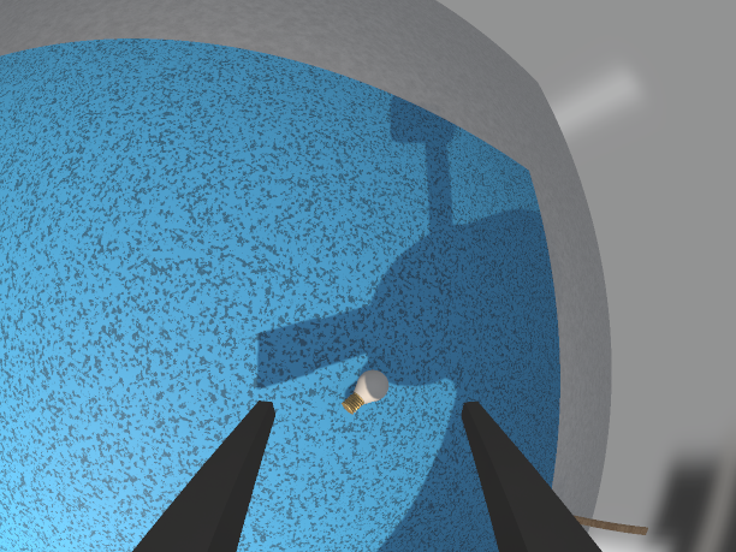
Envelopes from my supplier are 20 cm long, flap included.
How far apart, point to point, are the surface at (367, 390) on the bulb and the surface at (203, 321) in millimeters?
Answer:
120
